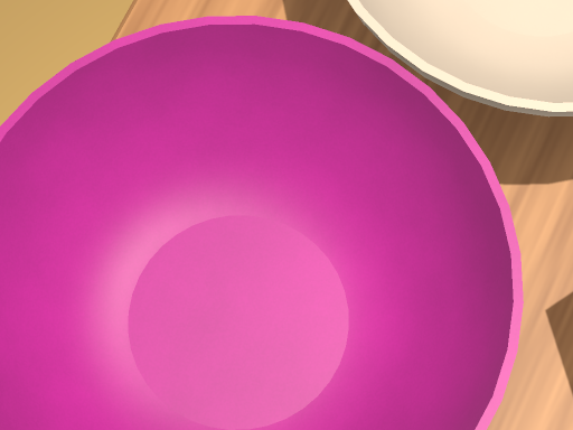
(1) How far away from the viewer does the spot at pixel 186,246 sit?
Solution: ~0.524m
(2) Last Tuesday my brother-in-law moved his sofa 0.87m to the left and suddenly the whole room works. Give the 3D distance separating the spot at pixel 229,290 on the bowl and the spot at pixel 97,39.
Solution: ~0.965m
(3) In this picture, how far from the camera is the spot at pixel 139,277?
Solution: ~0.522m
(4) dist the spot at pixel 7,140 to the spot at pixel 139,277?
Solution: ~0.066m
